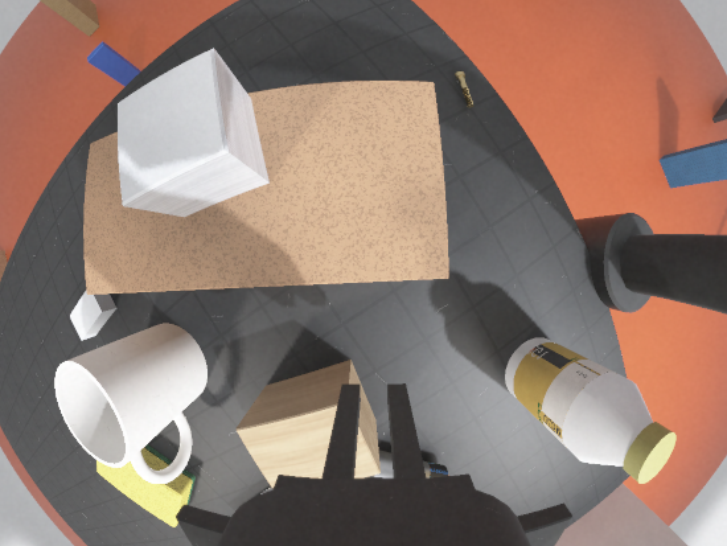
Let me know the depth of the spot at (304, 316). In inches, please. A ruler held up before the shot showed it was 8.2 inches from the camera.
8.2
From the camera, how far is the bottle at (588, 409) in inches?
4.5
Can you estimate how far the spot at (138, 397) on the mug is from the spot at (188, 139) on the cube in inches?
5.5
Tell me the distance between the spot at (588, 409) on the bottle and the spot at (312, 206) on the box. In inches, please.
6.8
